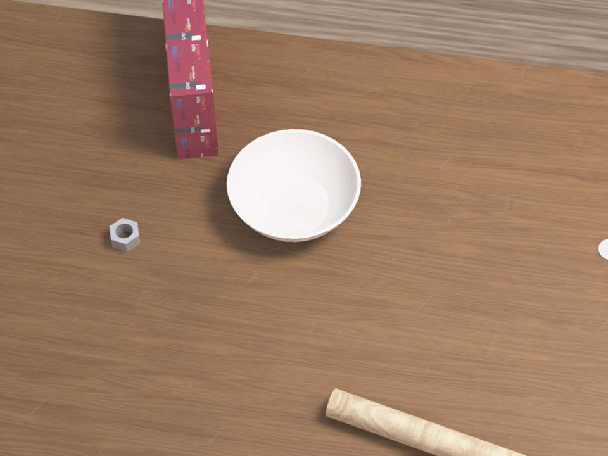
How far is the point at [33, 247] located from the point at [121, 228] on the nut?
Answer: approx 0.08 meters
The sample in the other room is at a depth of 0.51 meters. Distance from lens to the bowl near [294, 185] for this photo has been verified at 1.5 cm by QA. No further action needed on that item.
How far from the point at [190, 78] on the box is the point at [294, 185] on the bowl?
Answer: ~0.14 meters
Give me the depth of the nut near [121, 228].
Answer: Maybe 1.45 meters.
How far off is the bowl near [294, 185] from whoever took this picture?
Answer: That 1.5 cm doesn't fit this picture. I'd estimate 1.48 meters.
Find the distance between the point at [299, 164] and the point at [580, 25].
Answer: Roughly 1.09 meters in a straight line.
